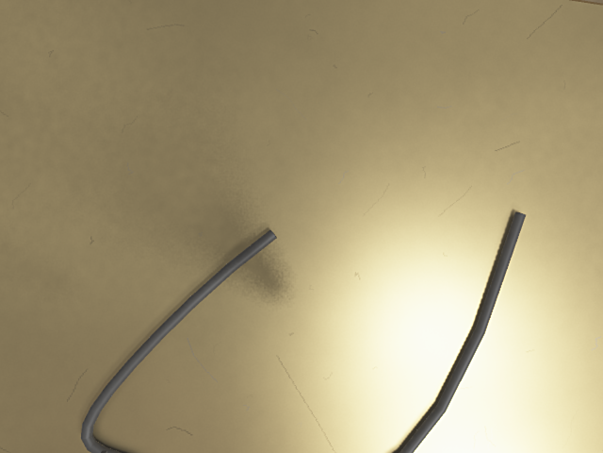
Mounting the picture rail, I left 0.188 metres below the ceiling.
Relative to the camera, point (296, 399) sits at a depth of 0.221 metres.
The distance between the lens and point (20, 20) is 0.214 metres.
